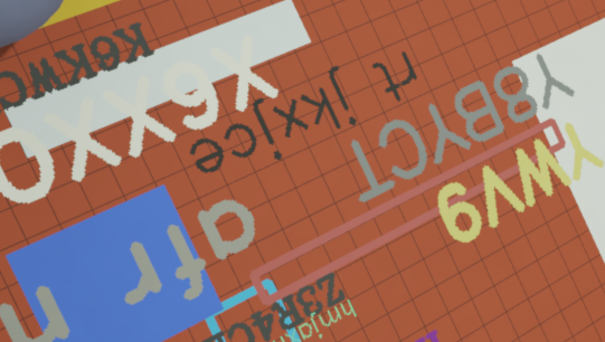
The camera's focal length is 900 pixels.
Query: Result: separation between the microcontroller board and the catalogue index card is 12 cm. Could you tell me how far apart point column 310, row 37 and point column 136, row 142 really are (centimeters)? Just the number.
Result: 8
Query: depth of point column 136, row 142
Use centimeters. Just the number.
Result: 31
